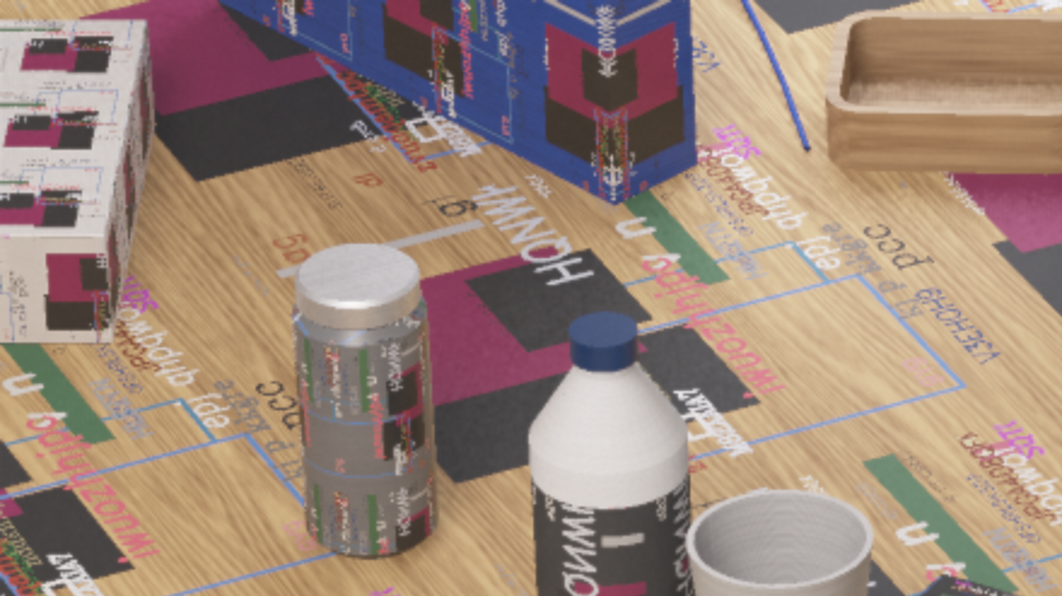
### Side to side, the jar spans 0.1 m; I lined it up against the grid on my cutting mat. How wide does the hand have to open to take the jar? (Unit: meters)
0.1 m

